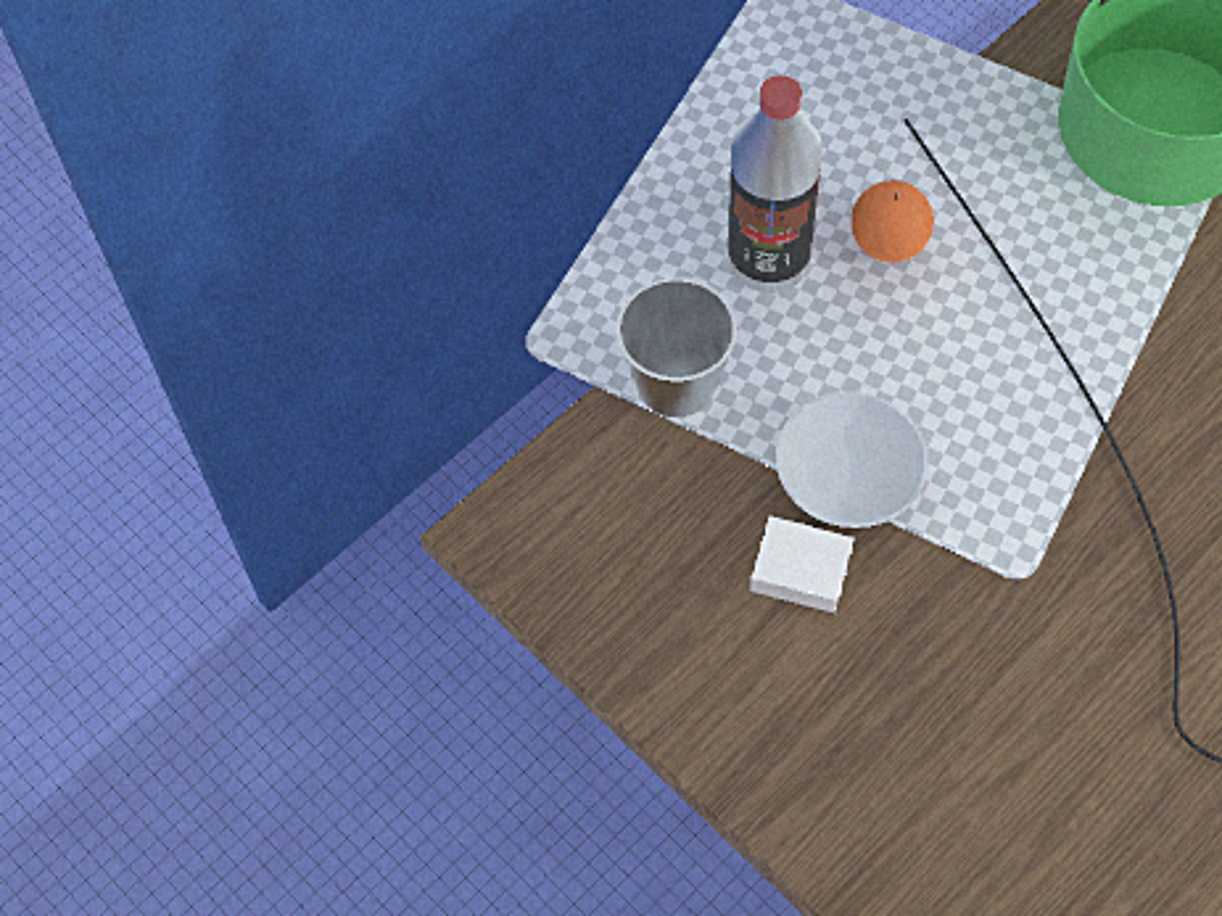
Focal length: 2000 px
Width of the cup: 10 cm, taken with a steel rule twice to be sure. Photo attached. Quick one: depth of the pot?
That's 202 cm.
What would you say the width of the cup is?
10 cm wide.
